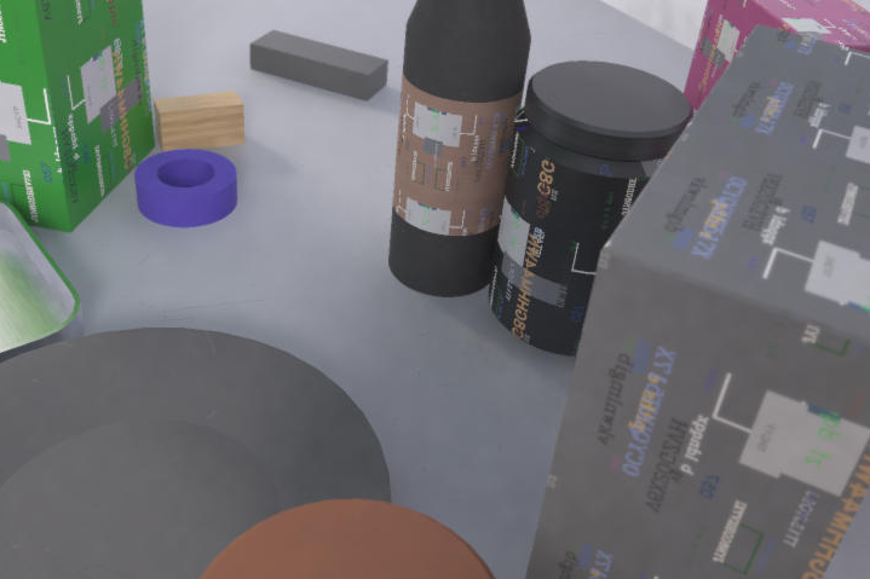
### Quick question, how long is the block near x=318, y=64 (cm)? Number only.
10.4

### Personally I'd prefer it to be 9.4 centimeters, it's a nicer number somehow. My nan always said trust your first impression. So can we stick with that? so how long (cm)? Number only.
10.4

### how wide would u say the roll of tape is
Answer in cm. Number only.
5.4

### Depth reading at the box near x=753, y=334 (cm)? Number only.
16.9

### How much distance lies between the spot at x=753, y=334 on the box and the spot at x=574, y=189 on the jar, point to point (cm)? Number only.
24.2

